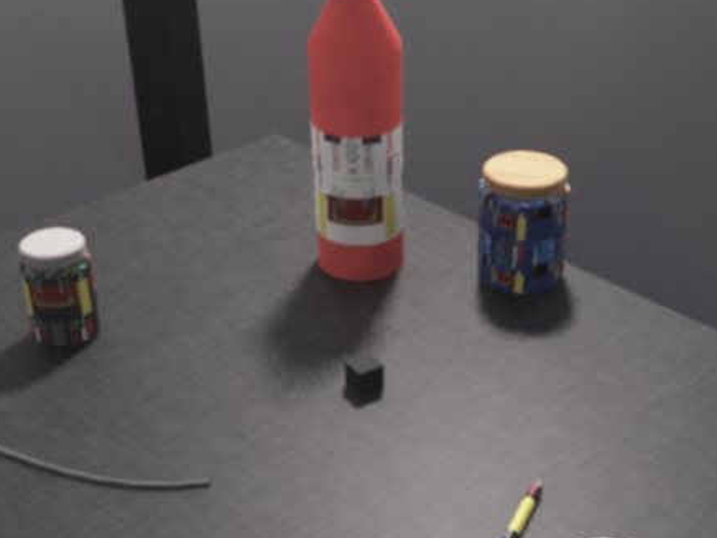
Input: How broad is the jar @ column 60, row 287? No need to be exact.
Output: approx. 2 inches
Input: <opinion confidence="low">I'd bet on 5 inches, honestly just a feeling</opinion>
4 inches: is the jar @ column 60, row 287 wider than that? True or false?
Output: false
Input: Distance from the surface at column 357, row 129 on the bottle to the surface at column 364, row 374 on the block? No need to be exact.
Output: approx. 10 inches
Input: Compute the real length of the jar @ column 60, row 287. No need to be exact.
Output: approx. 4 inches
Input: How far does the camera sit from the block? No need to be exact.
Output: approx. 42 inches
